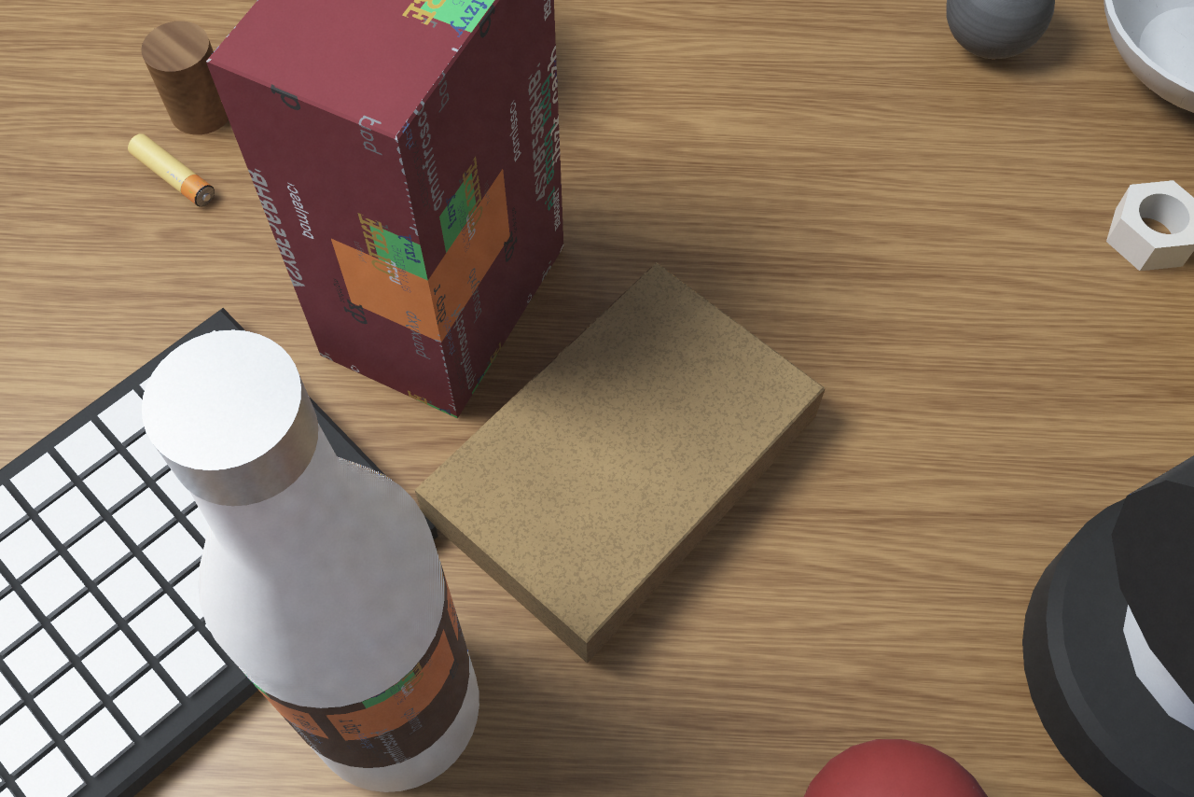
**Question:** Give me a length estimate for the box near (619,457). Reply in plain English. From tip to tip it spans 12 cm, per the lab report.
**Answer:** The true length of the box near (619,457), not its pixel size, is 12 cm.

